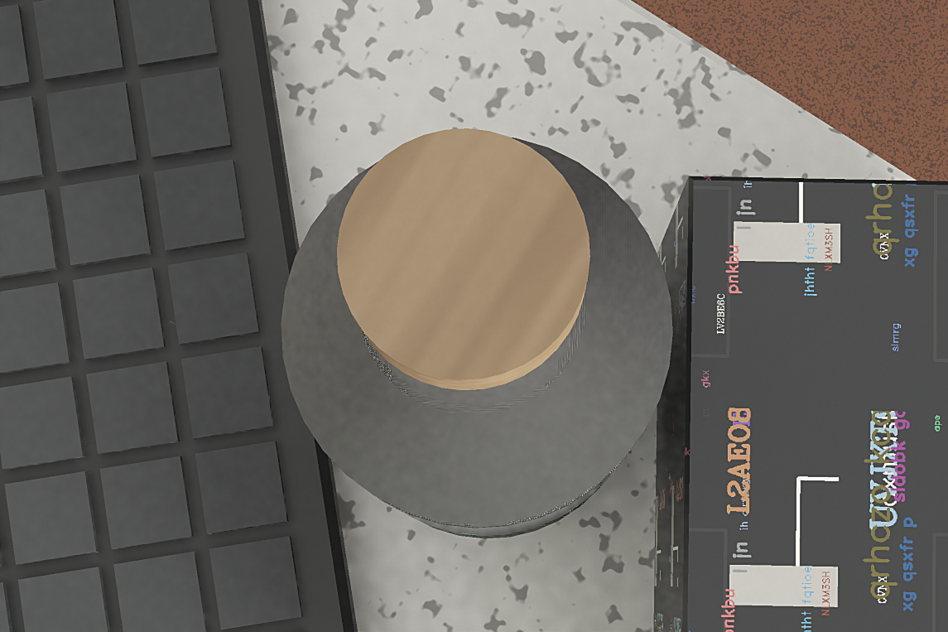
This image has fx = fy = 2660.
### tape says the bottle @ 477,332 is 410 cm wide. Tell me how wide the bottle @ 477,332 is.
410 cm can't be right. It looks like about 5.9 cm.

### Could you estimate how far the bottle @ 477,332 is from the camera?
31.4 cm.

